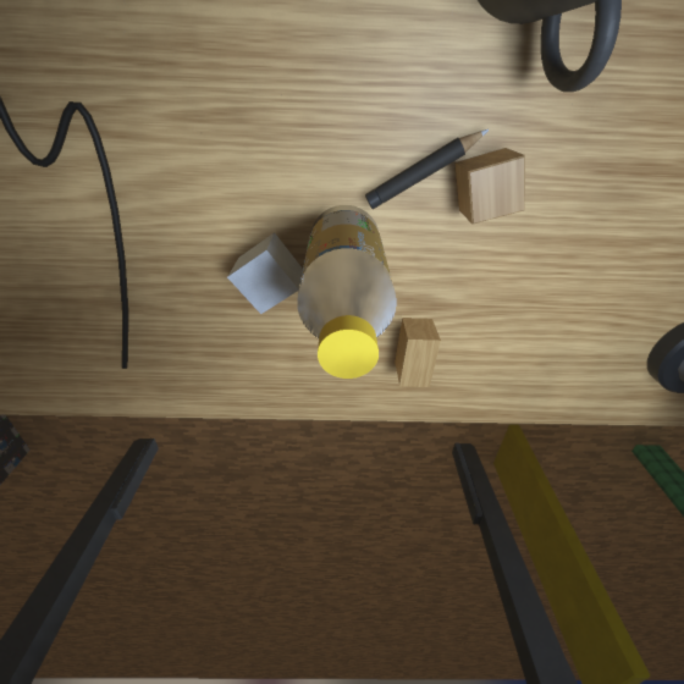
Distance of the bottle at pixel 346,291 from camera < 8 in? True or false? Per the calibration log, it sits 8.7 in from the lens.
false

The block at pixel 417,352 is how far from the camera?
15 in

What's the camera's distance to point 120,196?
13.1 in

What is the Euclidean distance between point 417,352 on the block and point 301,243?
6.3 in

